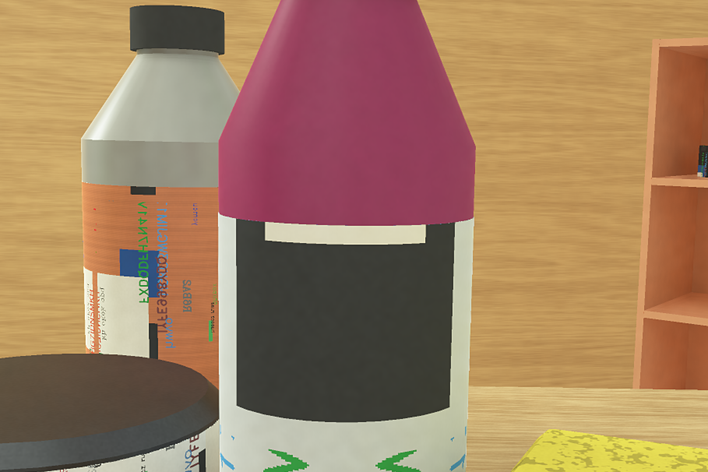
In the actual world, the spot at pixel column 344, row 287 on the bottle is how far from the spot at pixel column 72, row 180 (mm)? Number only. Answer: 2412
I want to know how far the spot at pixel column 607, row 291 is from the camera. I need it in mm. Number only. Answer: 2692
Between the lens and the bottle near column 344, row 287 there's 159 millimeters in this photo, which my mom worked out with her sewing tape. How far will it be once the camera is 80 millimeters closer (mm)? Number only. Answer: 79
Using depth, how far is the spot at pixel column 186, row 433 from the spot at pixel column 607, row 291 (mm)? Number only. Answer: 2479
